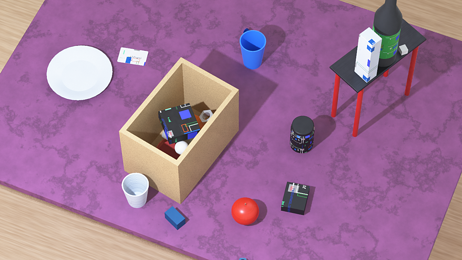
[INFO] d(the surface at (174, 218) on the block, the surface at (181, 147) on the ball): 0.2 m
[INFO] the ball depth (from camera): 3.93 m
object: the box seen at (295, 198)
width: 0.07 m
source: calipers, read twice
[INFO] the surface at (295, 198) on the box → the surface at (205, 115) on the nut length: 0.37 m
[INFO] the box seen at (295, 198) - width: 0.07 m
